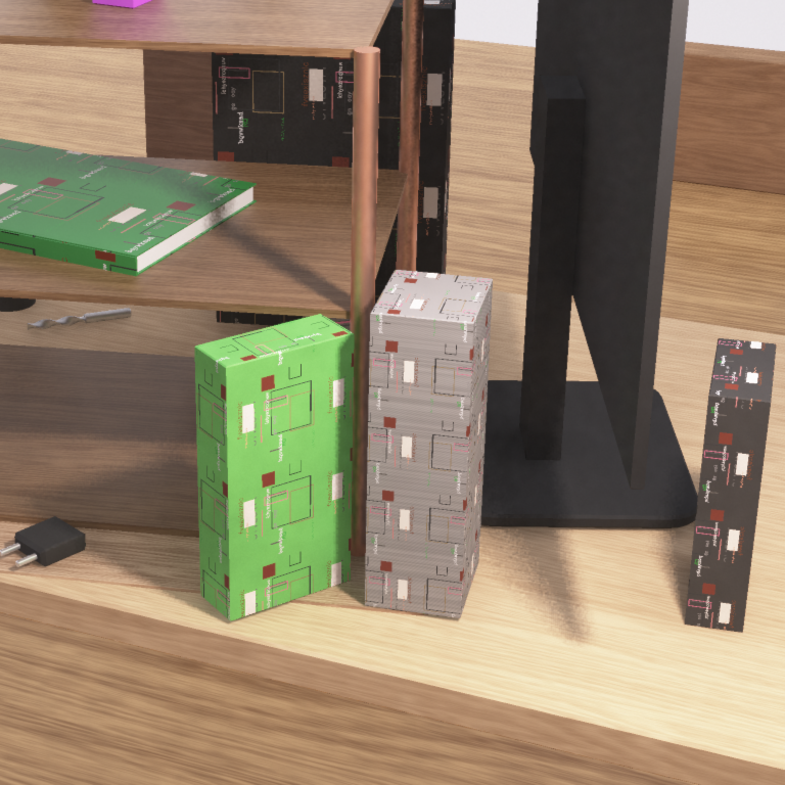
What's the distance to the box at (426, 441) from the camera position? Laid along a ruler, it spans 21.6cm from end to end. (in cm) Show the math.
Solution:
True span = 21.6 cm (from the question)
Opposite edges: (416, 612), (432, 273)
Span in the image = √((432 − 416)² + (612 − 273)²) = 339 px
Focal length ≈ 1880 px
Depth = focal length × true span ÷ span in the image = 1880 × 21.6 ÷ 339 = 119.8 cm
